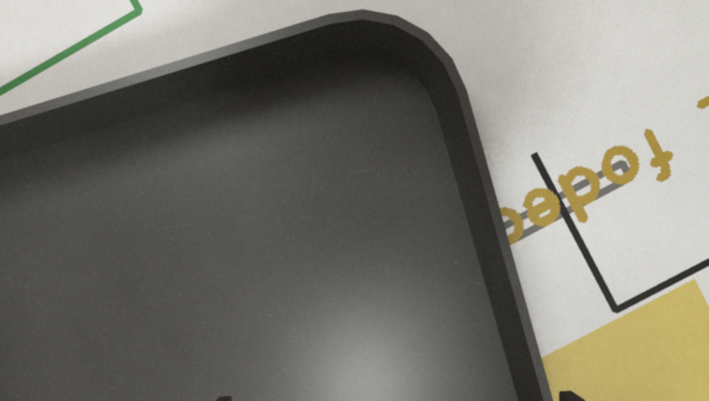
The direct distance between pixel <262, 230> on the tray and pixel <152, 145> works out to 70 millimeters.
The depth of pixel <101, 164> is 217 millimeters.
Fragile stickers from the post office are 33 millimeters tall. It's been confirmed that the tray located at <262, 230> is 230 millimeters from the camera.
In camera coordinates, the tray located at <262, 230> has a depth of 230 millimeters.
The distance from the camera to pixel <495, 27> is 225 millimeters.
